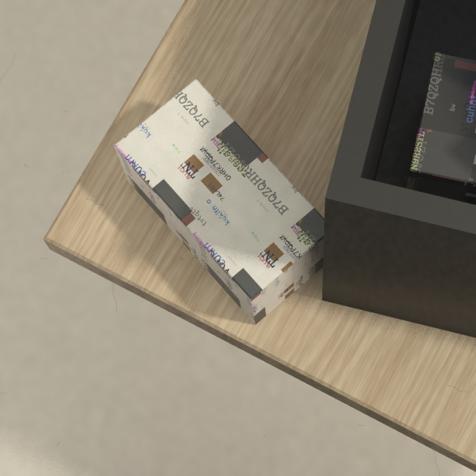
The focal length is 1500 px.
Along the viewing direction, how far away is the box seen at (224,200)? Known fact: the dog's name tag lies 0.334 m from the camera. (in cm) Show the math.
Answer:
Actual size ≈ 13.5 cm
Opposite edges: (151, 115), (301, 284)
Size in pixels = √((301 - 151)² + (284 - 115)²) = 226 px
Depth = focal length · actual size / size in pixels = 1500 · 13.5 / 226 = 89.6 cm
